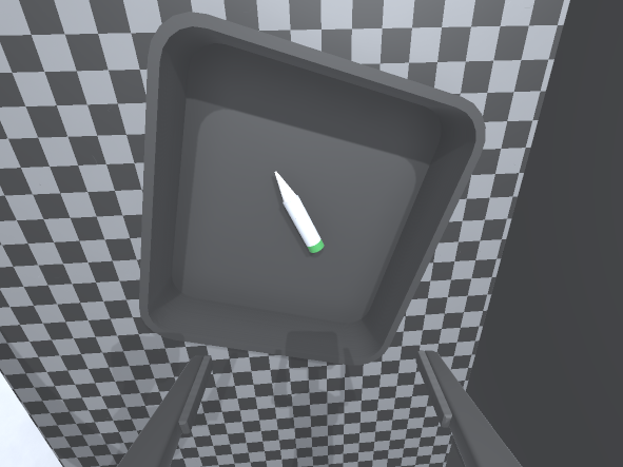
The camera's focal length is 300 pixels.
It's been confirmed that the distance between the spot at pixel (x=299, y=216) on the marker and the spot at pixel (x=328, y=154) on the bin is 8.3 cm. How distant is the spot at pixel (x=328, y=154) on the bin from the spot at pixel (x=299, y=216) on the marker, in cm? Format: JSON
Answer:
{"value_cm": 8.3}
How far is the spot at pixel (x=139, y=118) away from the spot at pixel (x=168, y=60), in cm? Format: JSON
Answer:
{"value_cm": 10.3}
